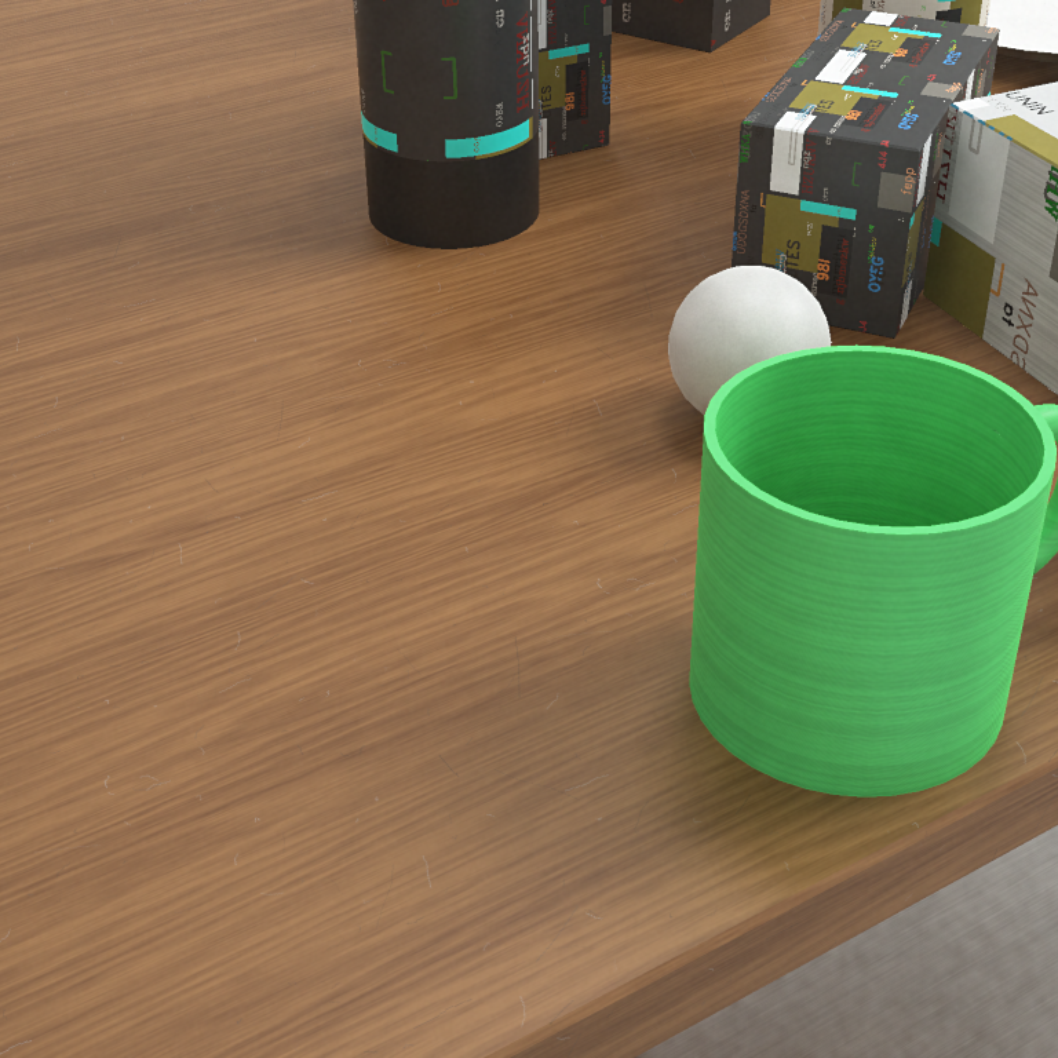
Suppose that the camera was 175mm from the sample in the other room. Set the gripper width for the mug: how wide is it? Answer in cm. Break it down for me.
Distance from the camera ≈ 44.8 cm
Edge pixels: (700, 506), (1021, 629)
Apparent size = √((1021 − 700)² + (629 − 506)²) = 344 px
Focal length ≈ 1700 px
Physical size = distance from the camera × apparent size / focal length = 44.8 × 344 / 1700 = 9.1 cm
